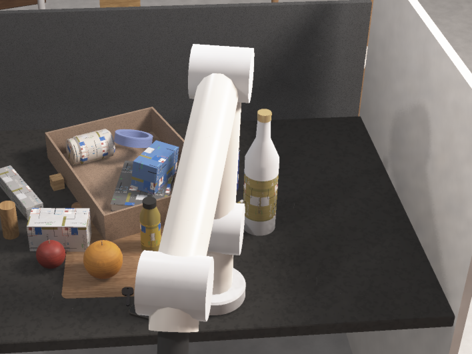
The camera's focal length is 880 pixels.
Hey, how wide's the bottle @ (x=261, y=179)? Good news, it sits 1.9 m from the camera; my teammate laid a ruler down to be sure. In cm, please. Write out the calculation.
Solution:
Depth ~ 190.0 cm (your figure)
Edge pixels: (244, 171), (278, 173)
Span in pixels = sqrt((278 - 244)**2 + (173 - 171)**2) = 34 px
Real span = depth * span in pixels / focal length = 190.0 * 34 / 880 = 7.3 cm
